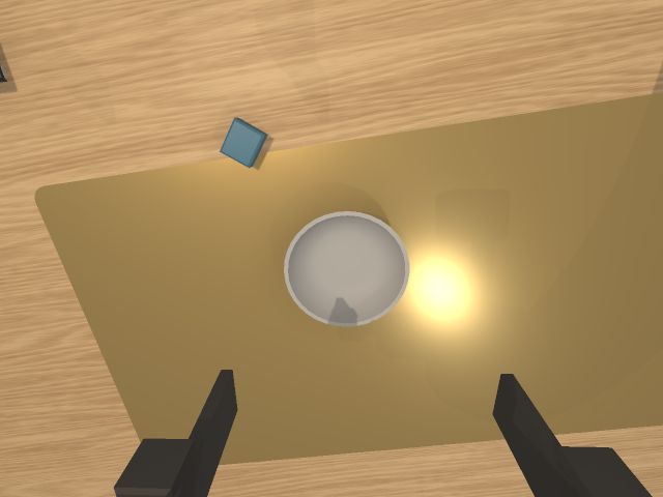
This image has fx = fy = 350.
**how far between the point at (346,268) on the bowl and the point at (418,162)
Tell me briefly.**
~0.094 meters

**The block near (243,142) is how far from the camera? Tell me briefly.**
About 0.229 meters from the camera.

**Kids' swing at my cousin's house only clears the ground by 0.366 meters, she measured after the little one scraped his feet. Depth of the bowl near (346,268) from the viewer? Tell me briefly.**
Maybe 0.269 meters.

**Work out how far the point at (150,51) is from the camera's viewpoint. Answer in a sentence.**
The camera is 0.224 meters from the point at (150,51).

